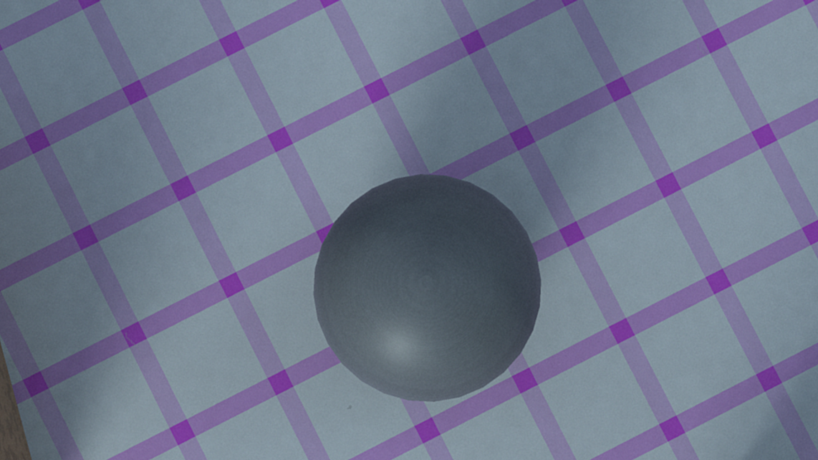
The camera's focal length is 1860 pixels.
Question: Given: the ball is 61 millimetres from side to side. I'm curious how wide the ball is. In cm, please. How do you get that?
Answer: True size ≈ 6.1 cm, as given
There's nothing to calculate: the width is 6.1 cm.
